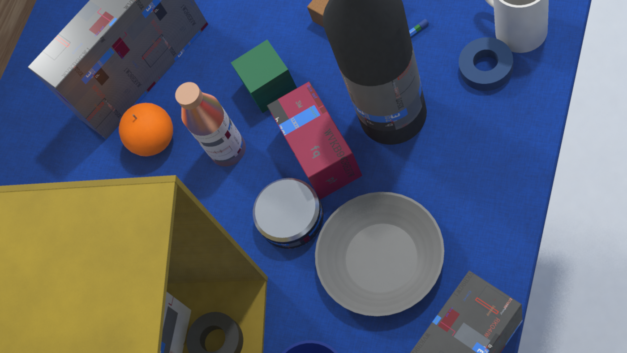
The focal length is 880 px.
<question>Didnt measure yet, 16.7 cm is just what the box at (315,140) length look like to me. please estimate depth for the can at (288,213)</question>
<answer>approx. 108.9 cm</answer>
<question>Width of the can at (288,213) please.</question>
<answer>approx. 8.3 cm</answer>
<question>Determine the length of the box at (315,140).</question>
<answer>approx. 13.5 cm</answer>
